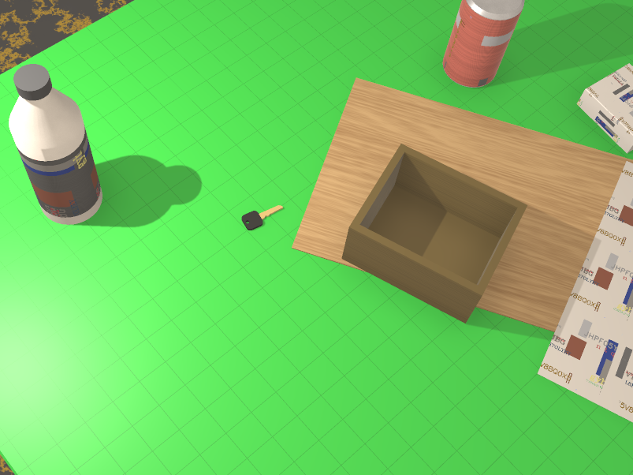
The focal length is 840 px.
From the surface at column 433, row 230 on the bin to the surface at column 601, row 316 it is 7.6 inches.
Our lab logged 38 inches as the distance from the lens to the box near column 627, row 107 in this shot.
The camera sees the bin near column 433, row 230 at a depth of 35.2 inches.
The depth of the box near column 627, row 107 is 38 inches.
